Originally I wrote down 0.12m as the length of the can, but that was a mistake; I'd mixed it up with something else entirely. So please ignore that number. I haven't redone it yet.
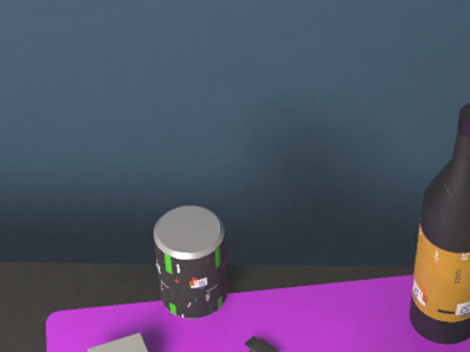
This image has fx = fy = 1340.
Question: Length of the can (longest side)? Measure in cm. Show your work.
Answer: Depth ≈ 143.1 cm
Opposite edges: (187, 205), (194, 317)
Apparent span = √((194 − 187)² + (317 − 205)²) = 112 px
Physical span = depth × apparent span ÷ focal length = 143.1 × 112 ÷ 1340 = 12.0 cm
